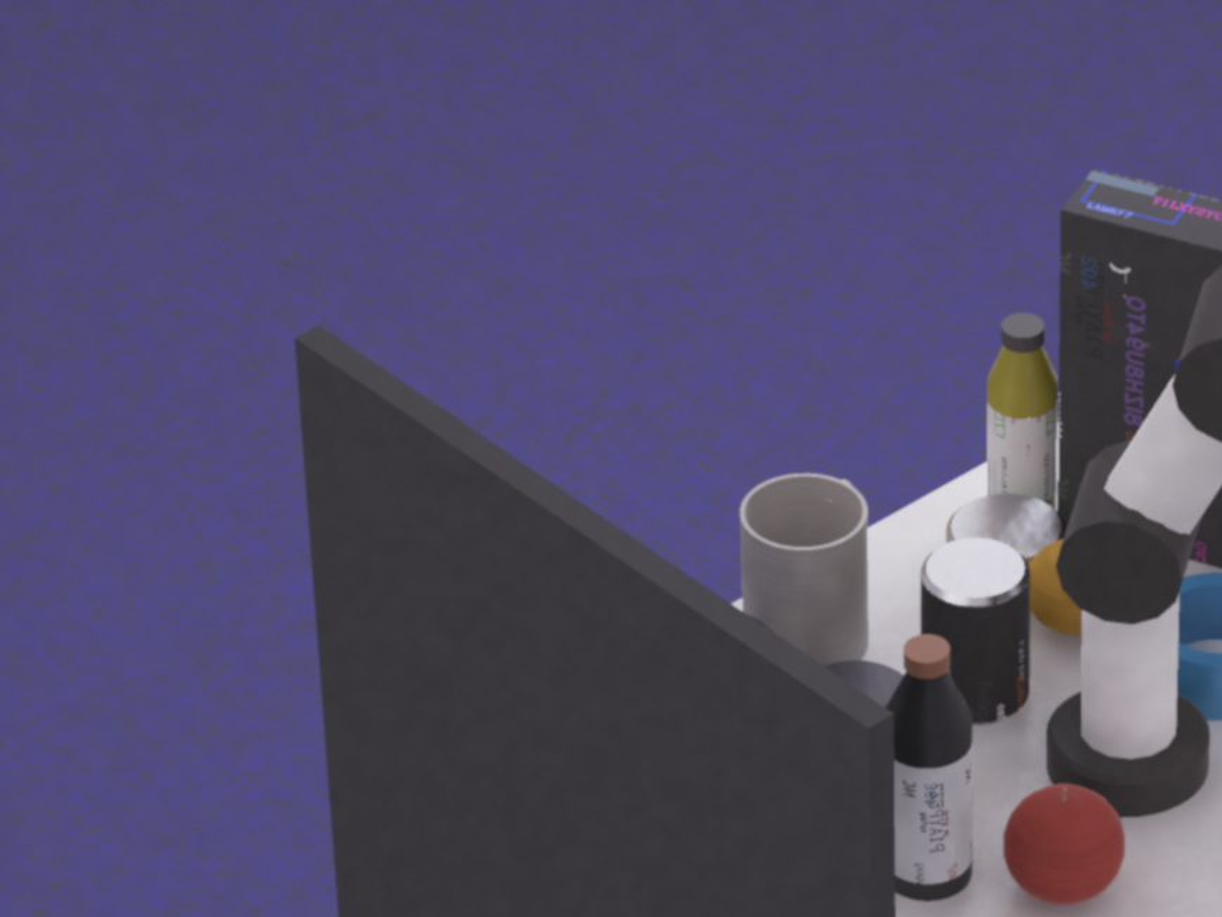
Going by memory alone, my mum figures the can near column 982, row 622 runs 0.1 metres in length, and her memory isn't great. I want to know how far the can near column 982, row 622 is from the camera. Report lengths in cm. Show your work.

Physical size ≈ 12.7 cm
Edges: (975, 539), (975, 725)
Apparent size = 725 − 539 = 186 px
Focal length ≈ 6510 px
Depth = focal length × physical size ÷ apparent size = 6510 × 12.7 ÷ 186 = 444.5 cm
